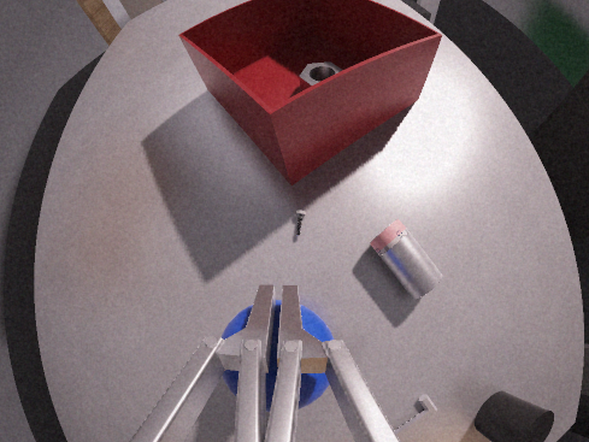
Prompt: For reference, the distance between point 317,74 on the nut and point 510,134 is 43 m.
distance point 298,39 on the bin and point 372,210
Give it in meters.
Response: 0.242 m.

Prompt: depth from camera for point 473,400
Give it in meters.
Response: 0.112 m.

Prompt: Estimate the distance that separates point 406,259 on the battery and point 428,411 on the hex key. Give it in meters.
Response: 0.122 m.

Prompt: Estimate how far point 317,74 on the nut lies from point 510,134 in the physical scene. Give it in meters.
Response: Roughly 0.23 m. The 43 m figure must have the wrong number or unit.

